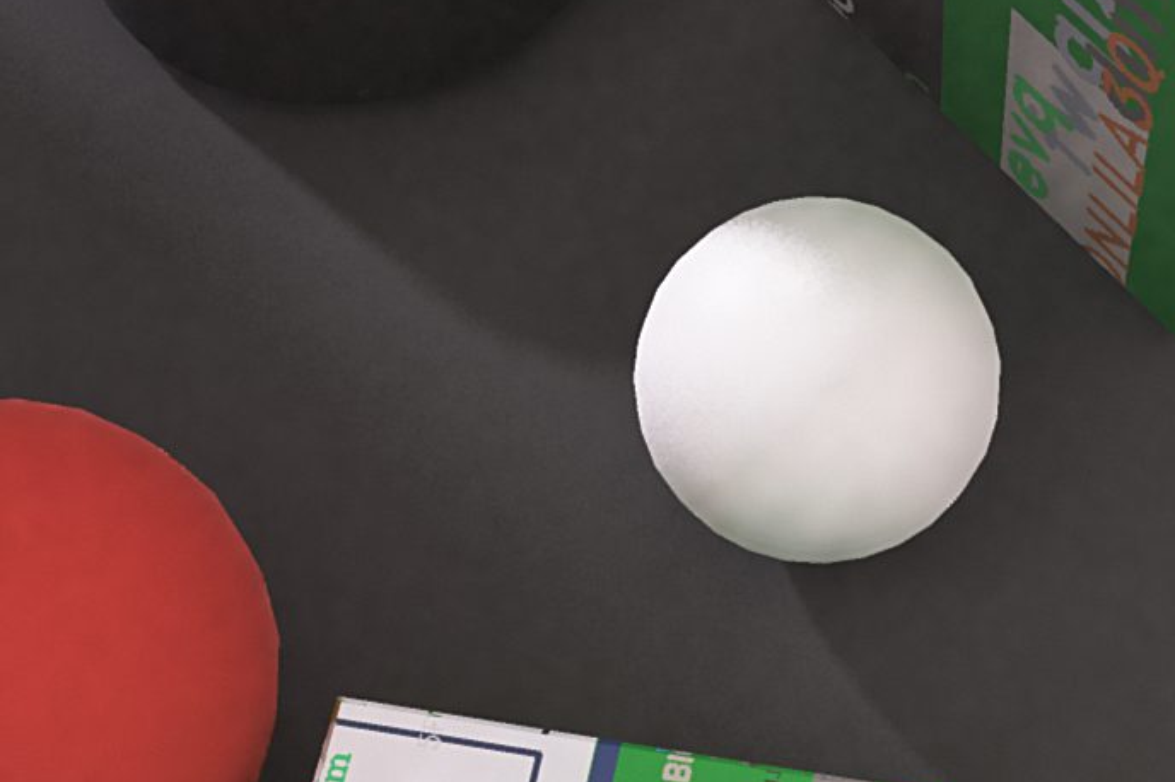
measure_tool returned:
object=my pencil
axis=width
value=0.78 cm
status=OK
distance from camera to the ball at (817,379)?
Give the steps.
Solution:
Real span: about 4.2 cm
Edge pixels: (688, 509), (945, 252)
Span in the image = sqrt((945 - 688)^2 + (509 - 252)^2) = 363 px
Focal length: about 2450 px
Distance from the camera = focal length * real span / span in the image = 2450 * 4.2 / 363 = 28.3 cm
